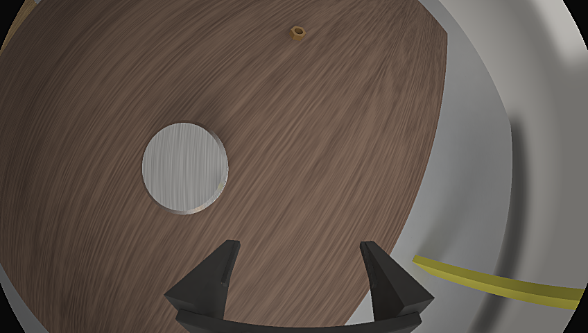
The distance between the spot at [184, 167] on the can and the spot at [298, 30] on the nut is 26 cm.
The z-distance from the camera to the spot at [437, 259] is 135 cm.
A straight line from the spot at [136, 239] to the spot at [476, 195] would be 291 cm long.
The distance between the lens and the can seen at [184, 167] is 17 cm.
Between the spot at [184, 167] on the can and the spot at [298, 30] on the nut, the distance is 26 cm.
